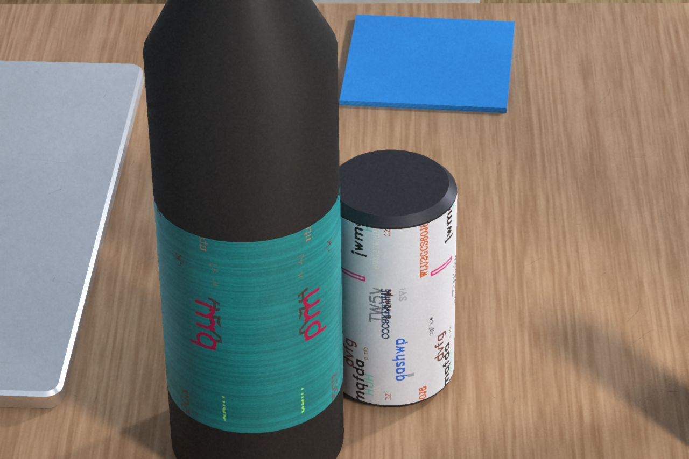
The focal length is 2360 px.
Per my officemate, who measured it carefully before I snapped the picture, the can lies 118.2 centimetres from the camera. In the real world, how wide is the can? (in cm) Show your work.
Distance from the camera ≈ 118.2 cm (your figure)
Endpoints: (342, 278), (455, 278)
Span in the image = 455 - 342 = 113 px
Actual span = distance from the camera * span in the image / focal length = 118.2 * 113 / 2360 = 5.7 cm
